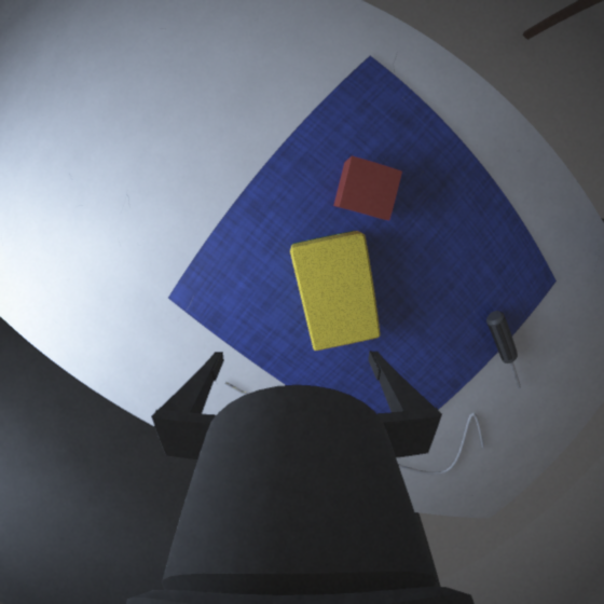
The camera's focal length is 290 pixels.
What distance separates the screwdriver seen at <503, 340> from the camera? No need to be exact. 0.28 meters
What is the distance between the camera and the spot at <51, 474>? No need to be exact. 0.32 meters
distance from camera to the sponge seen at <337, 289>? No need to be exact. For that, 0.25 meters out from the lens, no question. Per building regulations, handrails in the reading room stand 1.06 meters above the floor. 0.25 meters
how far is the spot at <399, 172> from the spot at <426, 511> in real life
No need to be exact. 0.57 meters
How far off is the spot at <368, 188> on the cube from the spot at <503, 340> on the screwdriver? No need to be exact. 0.23 meters
